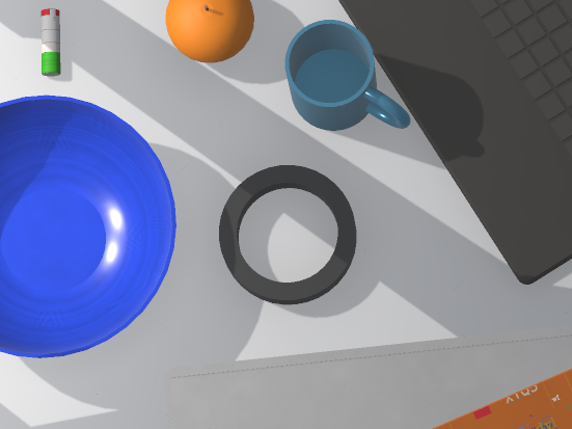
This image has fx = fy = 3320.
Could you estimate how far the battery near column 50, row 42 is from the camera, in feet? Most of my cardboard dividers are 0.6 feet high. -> Roughly 8.3 feet from the viewpoint.
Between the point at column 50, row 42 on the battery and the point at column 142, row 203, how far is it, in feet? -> Around 0.5 feet.
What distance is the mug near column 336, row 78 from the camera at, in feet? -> It's roughly 8.3 feet from the lens.
